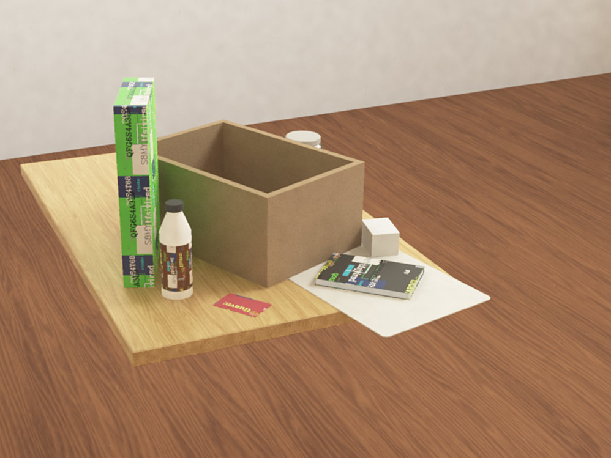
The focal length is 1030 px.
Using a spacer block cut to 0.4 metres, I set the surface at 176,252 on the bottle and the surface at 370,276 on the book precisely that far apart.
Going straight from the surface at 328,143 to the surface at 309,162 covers 3.3 metres.
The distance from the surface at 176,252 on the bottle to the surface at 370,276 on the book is 0.4 metres.
